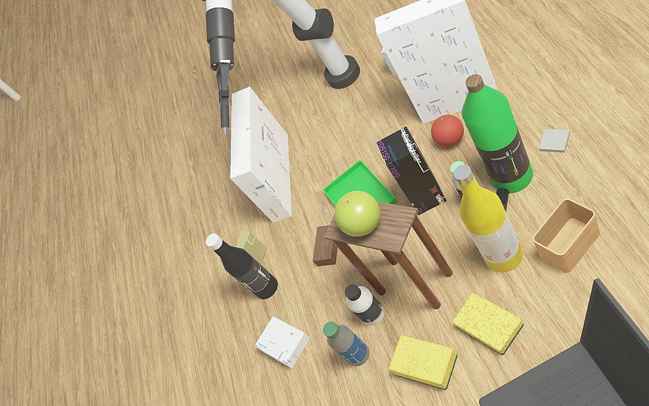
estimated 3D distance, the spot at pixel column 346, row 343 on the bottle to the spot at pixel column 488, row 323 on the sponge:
26.8 cm.
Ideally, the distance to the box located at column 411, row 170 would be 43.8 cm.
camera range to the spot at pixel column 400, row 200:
153.4 cm.
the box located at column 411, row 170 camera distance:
137.4 cm.
